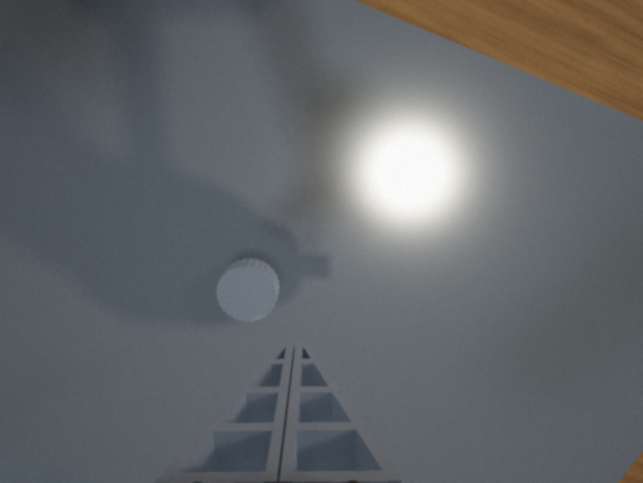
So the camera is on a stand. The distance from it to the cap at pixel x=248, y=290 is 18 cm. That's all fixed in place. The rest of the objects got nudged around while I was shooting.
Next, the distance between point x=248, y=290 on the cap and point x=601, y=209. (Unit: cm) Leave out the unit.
16
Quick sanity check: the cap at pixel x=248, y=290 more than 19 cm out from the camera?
Nope
